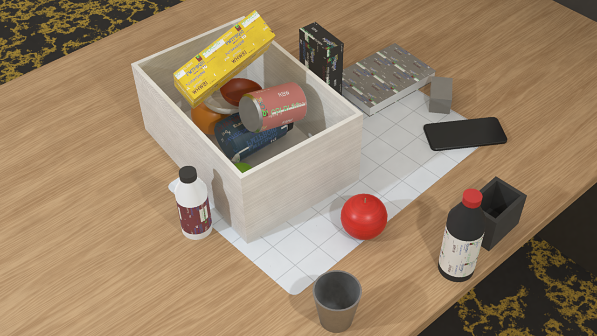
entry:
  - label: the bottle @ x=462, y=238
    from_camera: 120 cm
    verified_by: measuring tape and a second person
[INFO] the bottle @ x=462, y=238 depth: 120 cm
